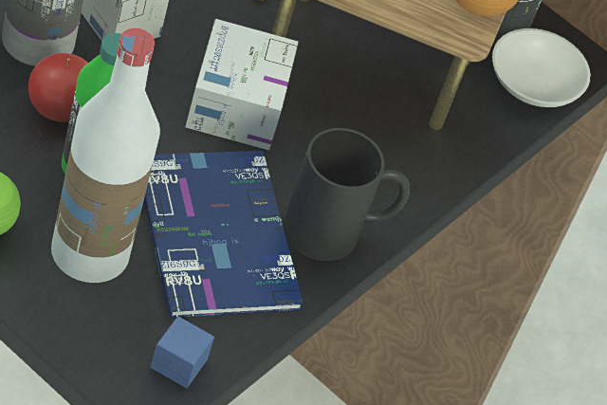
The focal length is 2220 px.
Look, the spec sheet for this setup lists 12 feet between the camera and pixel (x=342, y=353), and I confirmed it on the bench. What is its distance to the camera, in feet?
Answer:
The stated value is 12 feet.
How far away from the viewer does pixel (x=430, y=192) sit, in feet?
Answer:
8.8 feet from the camera.
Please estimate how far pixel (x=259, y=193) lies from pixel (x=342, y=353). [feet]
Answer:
I get 3.6 feet.
